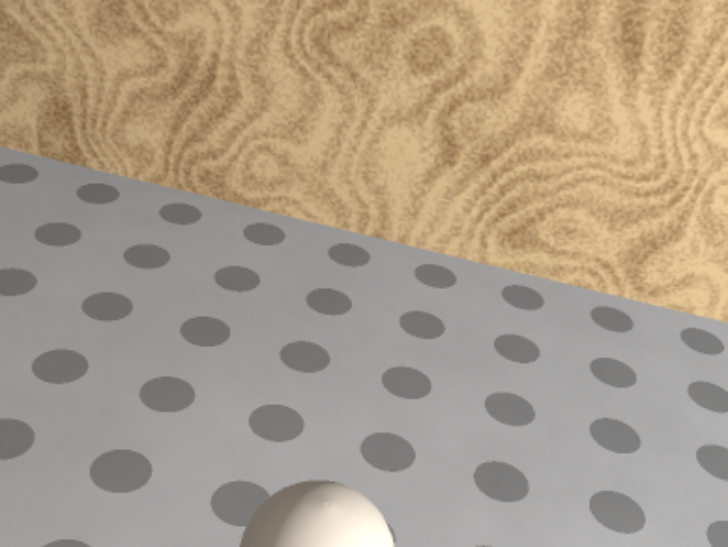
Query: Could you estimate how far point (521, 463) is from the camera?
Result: 31.9 cm.
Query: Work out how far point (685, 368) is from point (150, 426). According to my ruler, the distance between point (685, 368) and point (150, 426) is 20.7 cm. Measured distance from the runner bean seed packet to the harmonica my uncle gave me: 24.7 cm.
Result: 20.7 cm.
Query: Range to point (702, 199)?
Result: 43.6 cm.
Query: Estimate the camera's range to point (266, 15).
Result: 43.4 cm.
